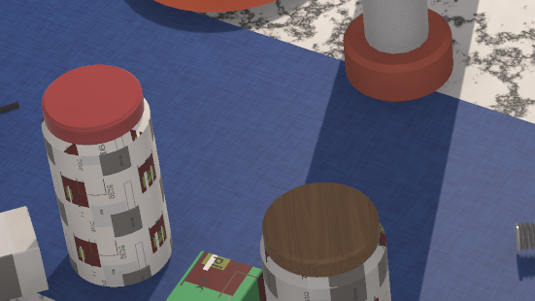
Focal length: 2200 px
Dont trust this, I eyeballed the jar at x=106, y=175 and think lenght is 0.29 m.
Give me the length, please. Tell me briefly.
It's 0.15 m long.

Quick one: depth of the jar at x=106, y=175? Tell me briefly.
Approximately 1.41 m.

